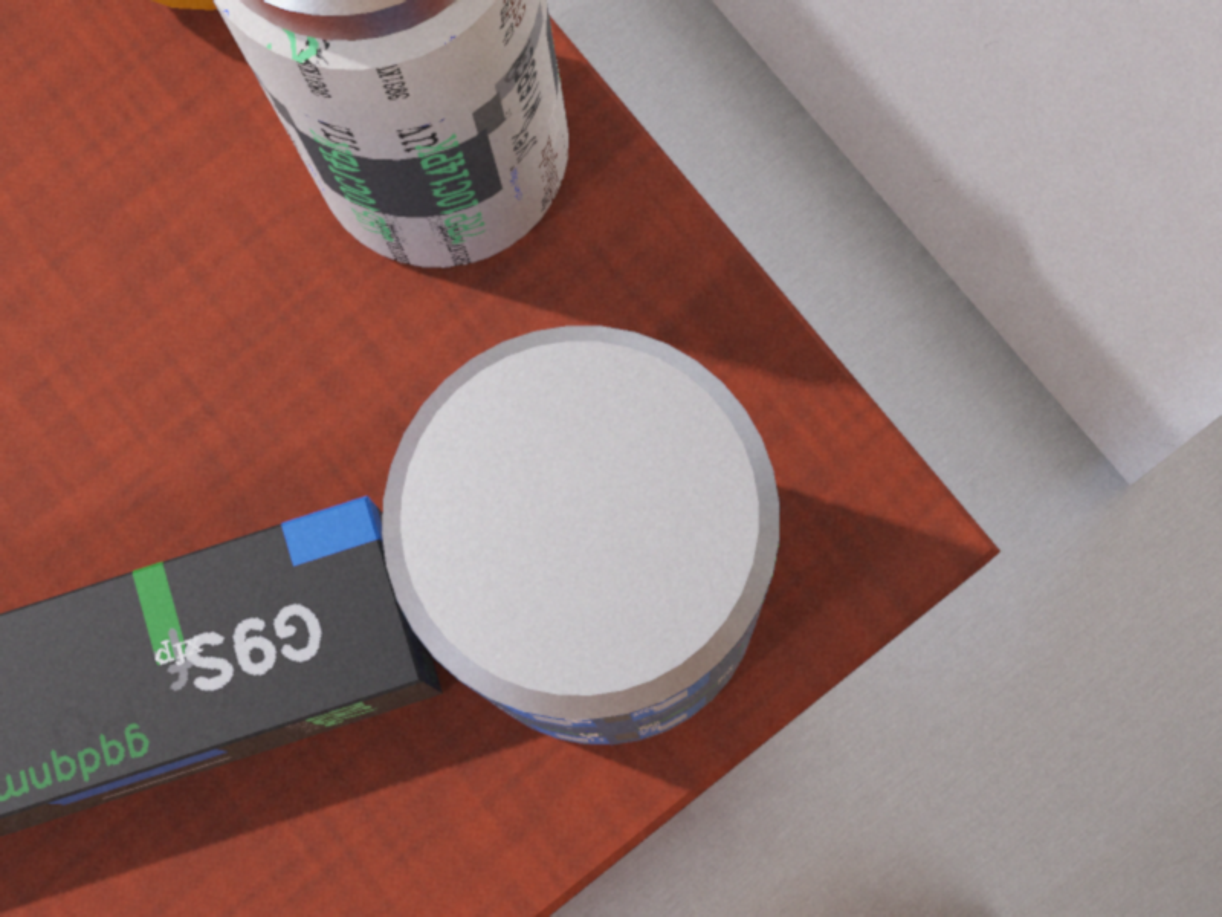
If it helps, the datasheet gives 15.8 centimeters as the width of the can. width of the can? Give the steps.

Physical size ≈ 15.8 cm (from the question)
Answer: 15.8 cm
